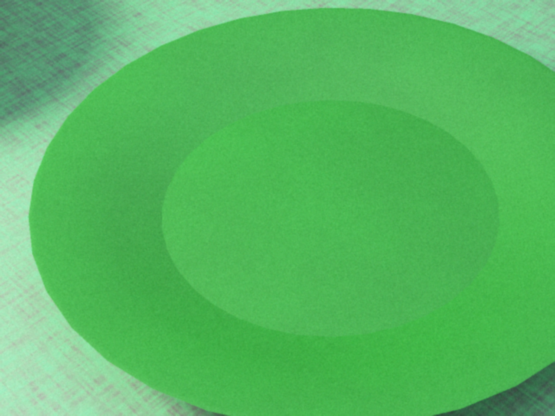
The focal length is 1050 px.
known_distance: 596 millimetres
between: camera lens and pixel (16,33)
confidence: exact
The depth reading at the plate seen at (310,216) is 474 millimetres.
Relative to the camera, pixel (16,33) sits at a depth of 596 millimetres.
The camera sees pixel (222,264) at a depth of 455 millimetres.
